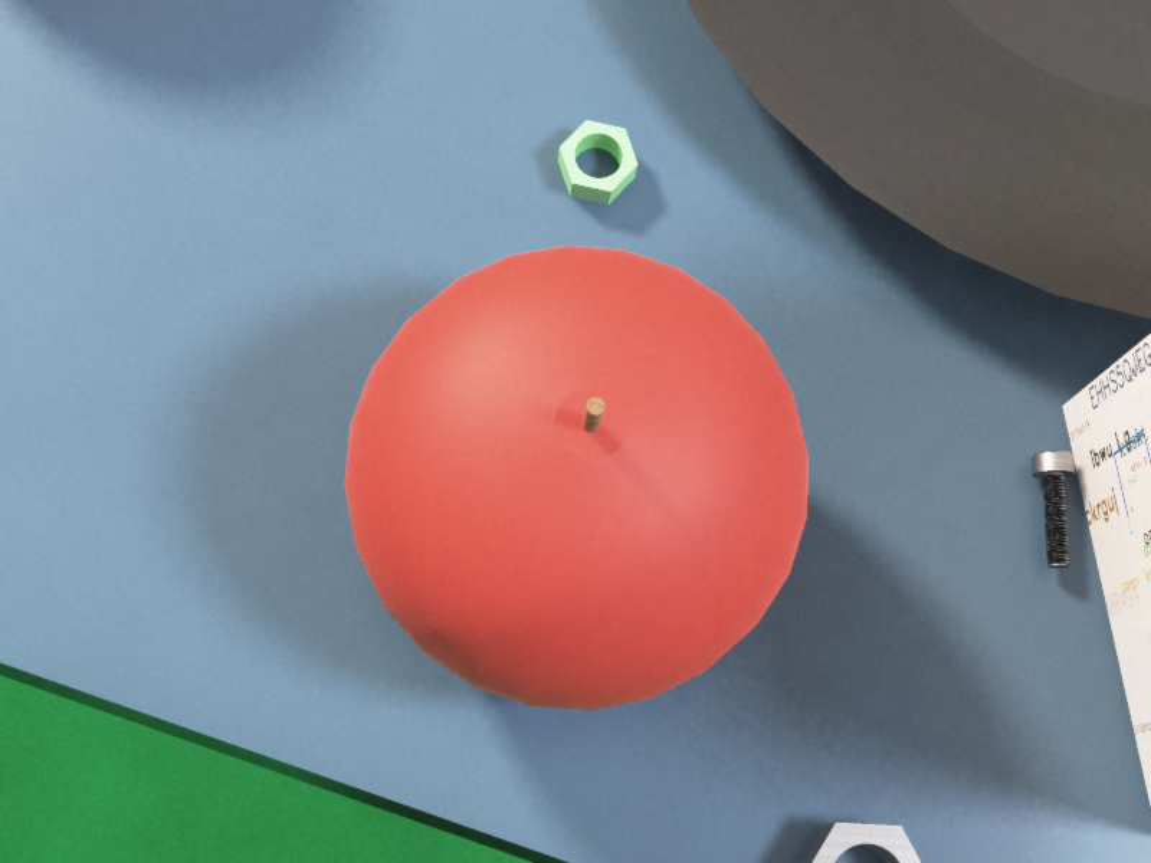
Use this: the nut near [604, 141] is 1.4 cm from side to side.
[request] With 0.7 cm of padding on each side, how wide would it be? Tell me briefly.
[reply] That would be 2.8 cm.
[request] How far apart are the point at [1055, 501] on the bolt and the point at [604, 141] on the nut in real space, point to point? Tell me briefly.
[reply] Straight line: 10.3 cm.
